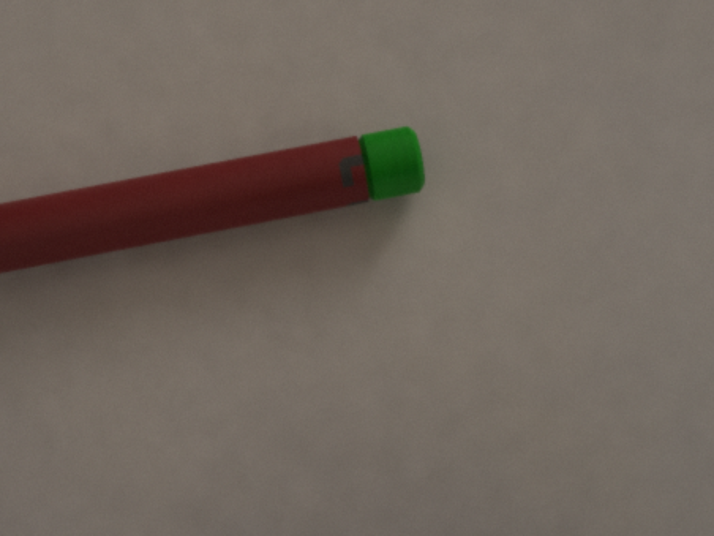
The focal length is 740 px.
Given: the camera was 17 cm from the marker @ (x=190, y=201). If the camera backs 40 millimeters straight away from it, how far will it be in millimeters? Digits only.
210
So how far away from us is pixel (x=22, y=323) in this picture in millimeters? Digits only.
182
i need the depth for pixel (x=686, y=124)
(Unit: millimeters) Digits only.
189
